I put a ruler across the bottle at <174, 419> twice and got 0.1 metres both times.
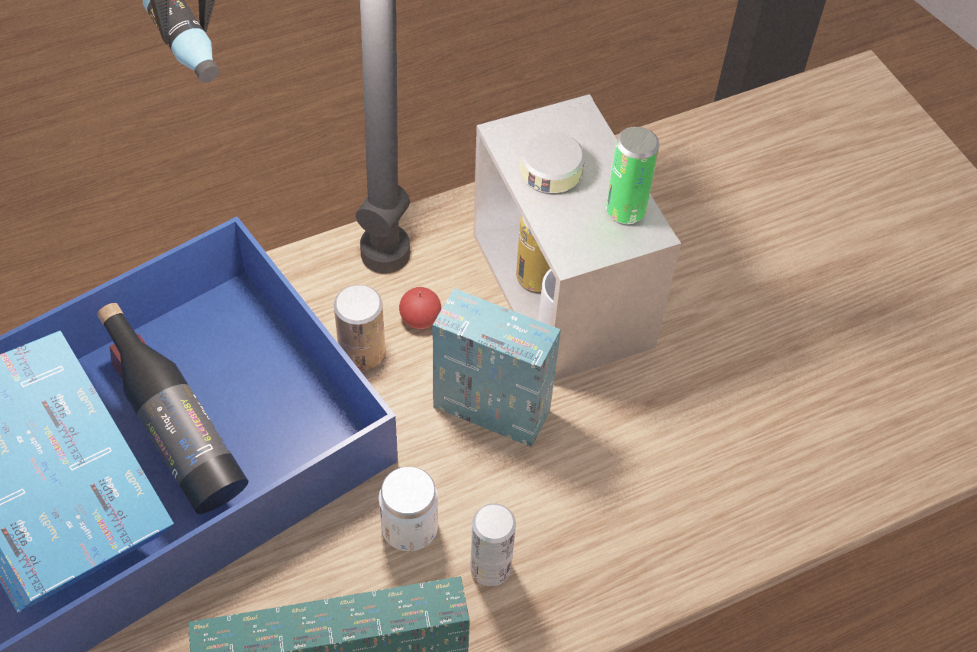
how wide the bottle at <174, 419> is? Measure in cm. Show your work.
Real span = 10.0 cm (your figure)
No estimate is needed, so the answer is 10.0 cm.
